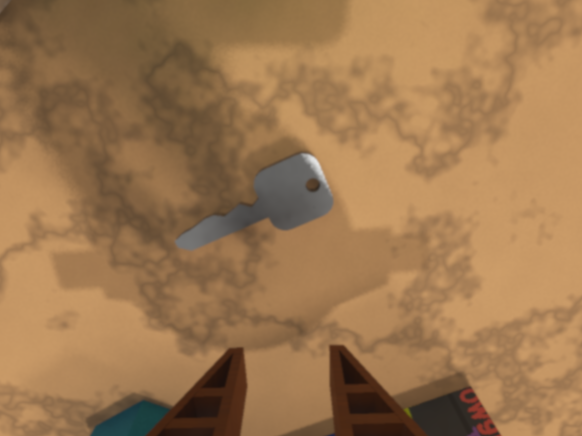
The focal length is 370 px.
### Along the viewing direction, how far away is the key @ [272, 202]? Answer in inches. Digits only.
4

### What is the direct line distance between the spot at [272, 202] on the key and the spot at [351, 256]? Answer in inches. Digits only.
1.2

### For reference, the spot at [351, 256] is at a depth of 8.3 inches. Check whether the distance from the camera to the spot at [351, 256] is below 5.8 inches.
No.

